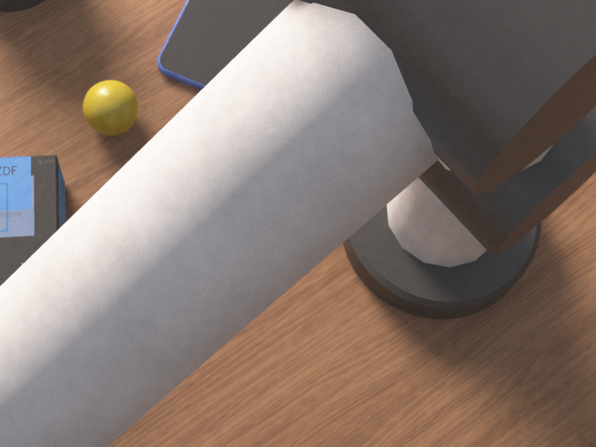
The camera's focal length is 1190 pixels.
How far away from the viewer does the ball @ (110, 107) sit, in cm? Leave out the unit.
84

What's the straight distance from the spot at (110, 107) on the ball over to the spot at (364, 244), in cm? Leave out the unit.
20.3

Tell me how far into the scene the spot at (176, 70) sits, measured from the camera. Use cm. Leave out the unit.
88.6

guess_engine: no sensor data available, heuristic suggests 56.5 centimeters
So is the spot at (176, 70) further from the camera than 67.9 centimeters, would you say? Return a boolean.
true

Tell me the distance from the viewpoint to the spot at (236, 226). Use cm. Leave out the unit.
43.6

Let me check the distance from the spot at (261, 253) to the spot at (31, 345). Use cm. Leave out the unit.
10.2

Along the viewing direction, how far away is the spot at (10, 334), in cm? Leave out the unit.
47.2

